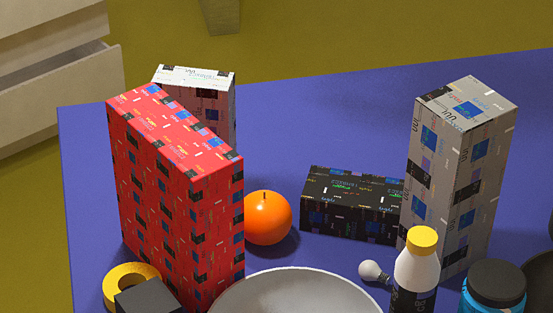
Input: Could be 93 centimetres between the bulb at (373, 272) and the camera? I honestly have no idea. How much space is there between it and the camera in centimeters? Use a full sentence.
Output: In camera coordinates, the bulb at (373, 272) has a depth of 105.3 centimetres.
